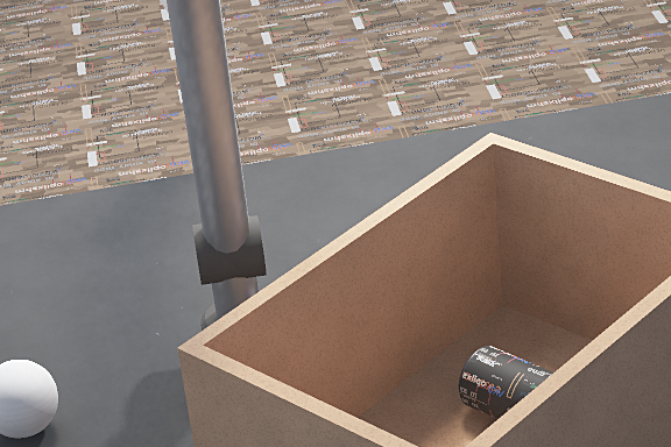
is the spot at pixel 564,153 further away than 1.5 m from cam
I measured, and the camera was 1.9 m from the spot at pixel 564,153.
Yes.
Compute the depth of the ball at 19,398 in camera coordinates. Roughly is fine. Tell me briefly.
That's 1.5 m.
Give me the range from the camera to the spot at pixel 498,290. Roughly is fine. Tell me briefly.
The depth is 1.7 m.
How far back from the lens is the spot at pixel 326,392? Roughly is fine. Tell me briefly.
1.5 m.
